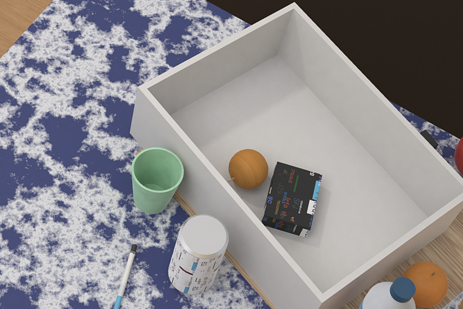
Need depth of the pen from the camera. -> That's 144 cm.
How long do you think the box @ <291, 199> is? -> I'd put the box @ <291, 199> at 10 cm.
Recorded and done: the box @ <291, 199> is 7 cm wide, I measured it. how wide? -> That's given as 7 cm.
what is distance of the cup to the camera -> 148 cm from the camera.
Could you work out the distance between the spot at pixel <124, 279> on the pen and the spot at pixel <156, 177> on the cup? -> 16 cm
